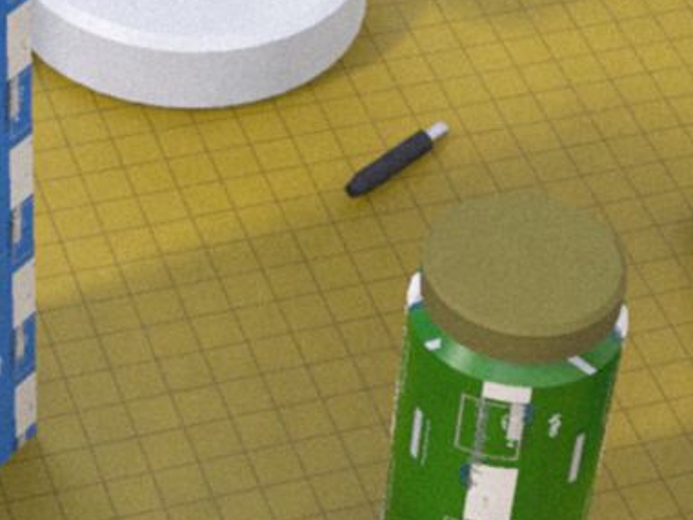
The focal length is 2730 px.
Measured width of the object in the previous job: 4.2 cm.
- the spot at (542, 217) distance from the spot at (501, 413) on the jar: 5.9 cm
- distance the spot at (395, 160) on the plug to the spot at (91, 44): 12.1 cm
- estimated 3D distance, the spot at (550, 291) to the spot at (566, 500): 7.7 cm
